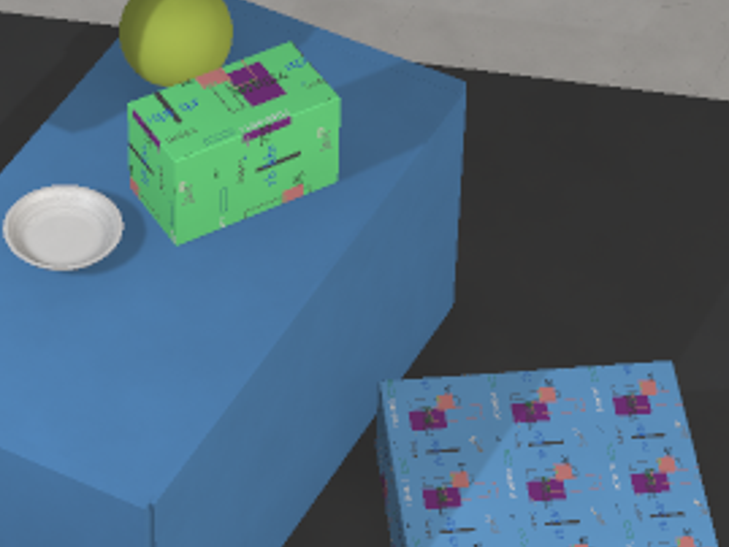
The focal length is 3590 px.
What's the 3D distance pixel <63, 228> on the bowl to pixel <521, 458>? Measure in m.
0.36
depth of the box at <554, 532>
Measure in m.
2.47
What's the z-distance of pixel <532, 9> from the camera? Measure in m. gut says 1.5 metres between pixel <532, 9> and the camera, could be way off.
4.36
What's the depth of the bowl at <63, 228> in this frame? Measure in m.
2.44
